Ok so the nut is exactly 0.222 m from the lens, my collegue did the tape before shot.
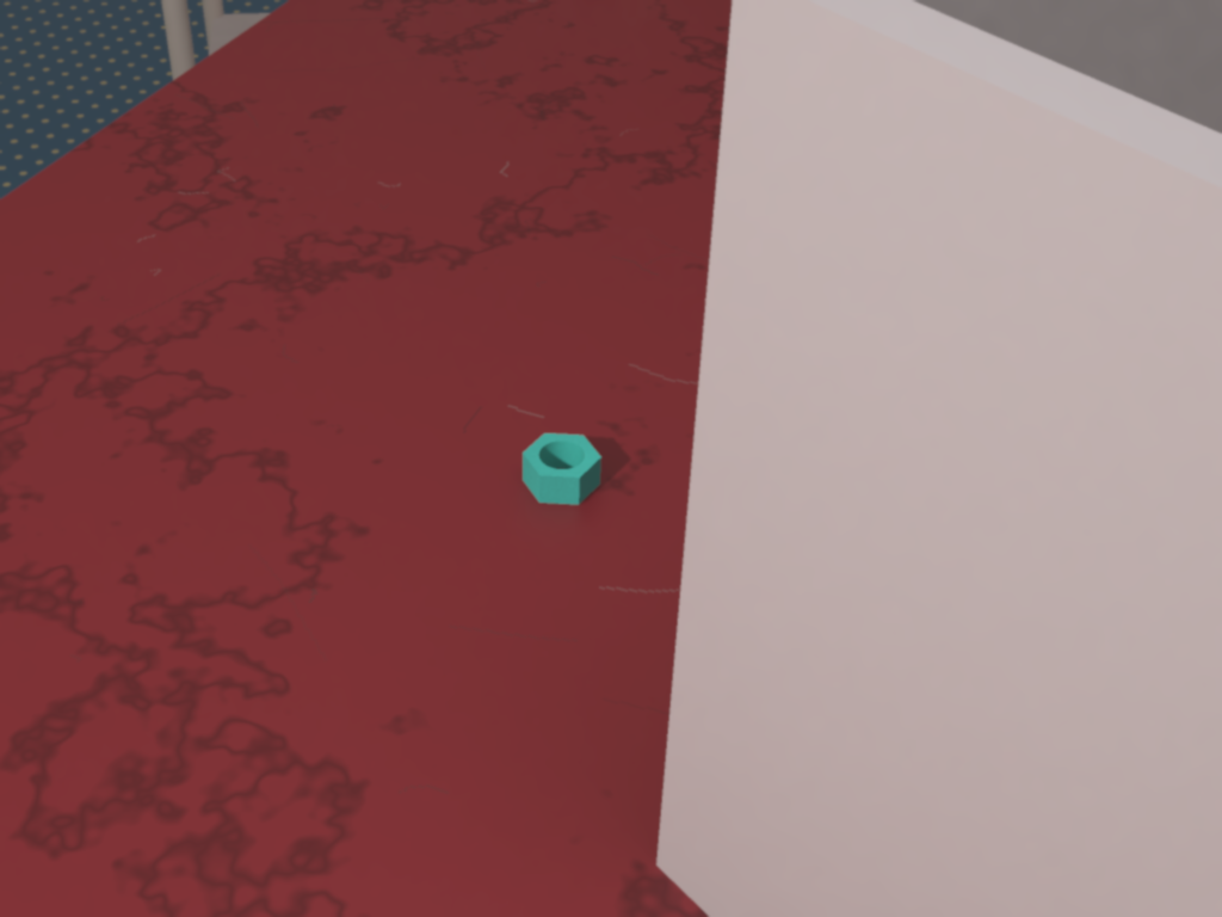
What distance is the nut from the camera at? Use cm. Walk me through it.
Depth ~ 22.2 cm, as given
Answer: 22.2 cm
